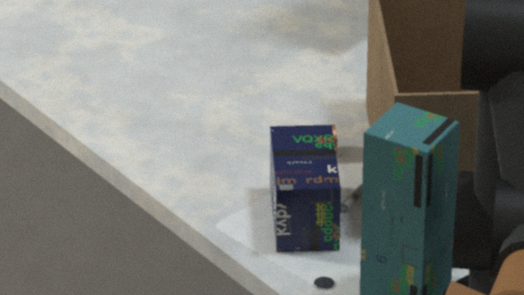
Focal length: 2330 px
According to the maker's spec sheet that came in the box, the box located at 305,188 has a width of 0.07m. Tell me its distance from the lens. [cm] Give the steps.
Physical size = 7.0 cm, as given
Opposite edges: (270, 189), (340, 187)
Size in pixels = sqrt((340 - 270)^2 + (189 - 187)^2) = 70 px
Depth = focal length * physical size / size in pixels = 2330 * 7.0 / 70 = 233.0 cm
